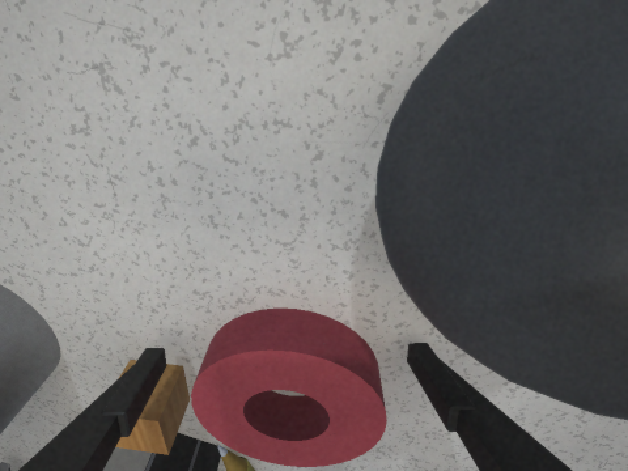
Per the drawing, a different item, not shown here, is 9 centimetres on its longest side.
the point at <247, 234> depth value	10.2 centimetres
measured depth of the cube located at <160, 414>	11.8 centimetres
